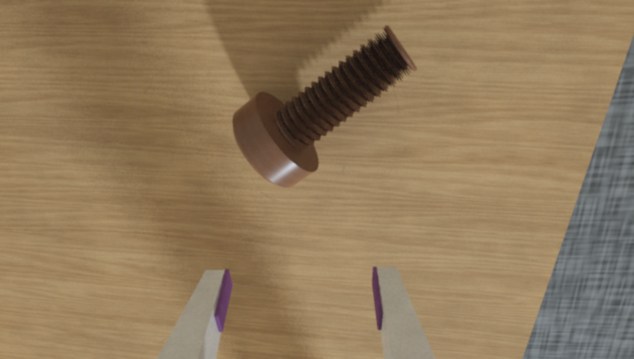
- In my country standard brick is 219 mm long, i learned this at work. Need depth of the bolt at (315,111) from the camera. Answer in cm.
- 15.3 cm
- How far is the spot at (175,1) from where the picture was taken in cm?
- 16.6 cm
